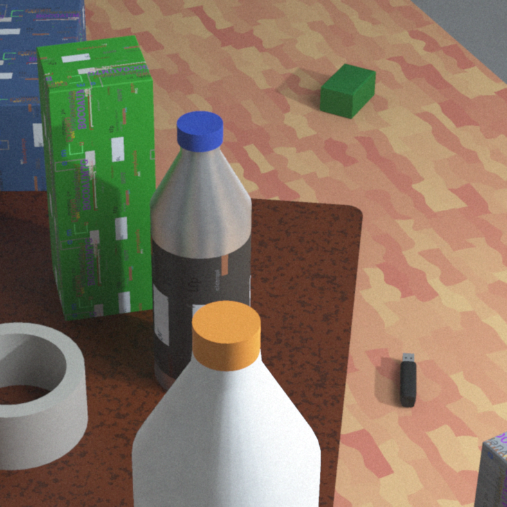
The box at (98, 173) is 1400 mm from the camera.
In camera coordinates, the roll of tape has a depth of 1304 mm.
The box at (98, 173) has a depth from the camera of 1400 mm.
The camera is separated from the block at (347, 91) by 1744 mm.
